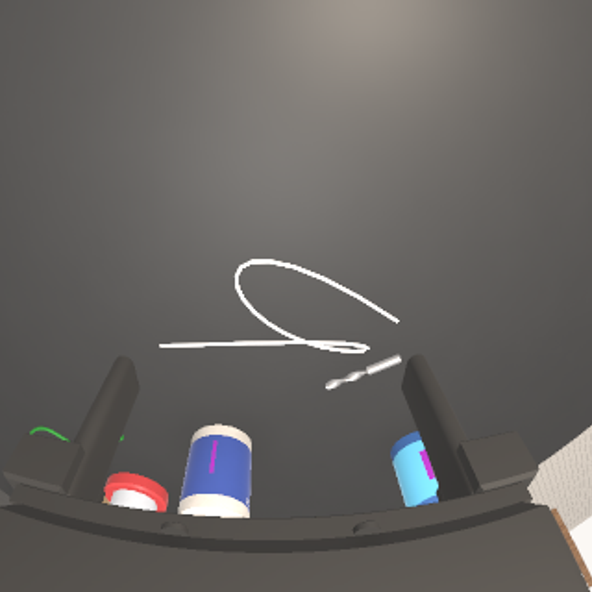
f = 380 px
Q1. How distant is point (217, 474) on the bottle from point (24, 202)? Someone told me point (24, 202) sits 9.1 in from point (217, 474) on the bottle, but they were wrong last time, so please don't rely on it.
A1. approximately 12.2 in

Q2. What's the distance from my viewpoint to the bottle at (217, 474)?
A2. approximately 13.5 in

